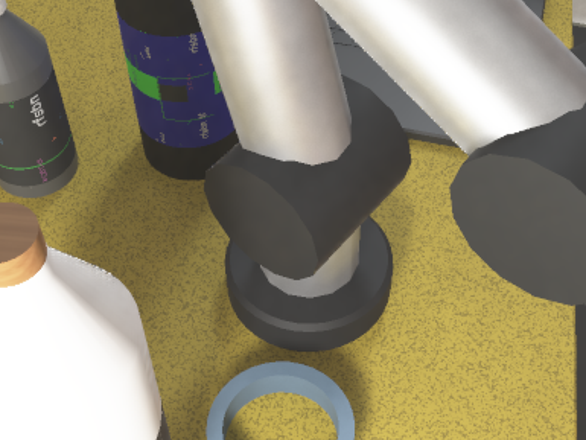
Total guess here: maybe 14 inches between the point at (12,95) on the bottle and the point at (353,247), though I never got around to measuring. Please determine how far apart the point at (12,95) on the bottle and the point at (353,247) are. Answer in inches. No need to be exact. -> Close to 11 inches.
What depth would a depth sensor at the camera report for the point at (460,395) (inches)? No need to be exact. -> Close to 27 inches.
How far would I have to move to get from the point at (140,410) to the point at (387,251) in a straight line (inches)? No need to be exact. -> It's about 12 inches.
